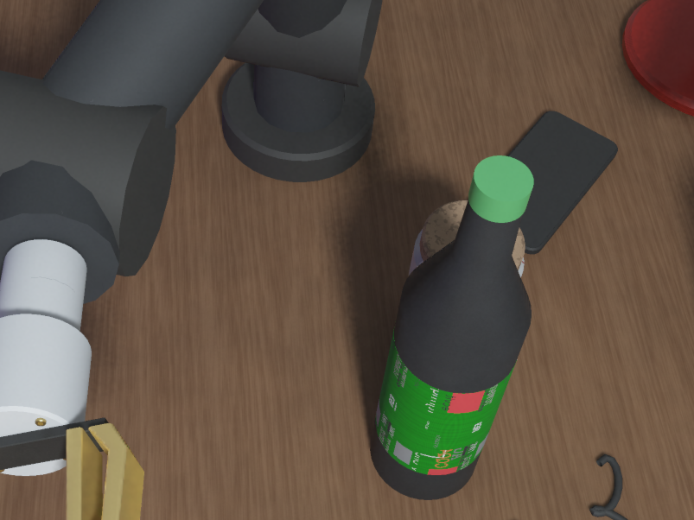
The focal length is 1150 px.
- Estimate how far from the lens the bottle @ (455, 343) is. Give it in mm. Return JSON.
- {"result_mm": 645}
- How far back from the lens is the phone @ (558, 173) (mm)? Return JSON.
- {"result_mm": 975}
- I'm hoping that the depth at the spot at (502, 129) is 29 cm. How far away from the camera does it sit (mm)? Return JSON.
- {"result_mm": 1011}
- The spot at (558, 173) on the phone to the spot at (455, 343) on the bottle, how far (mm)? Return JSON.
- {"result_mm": 370}
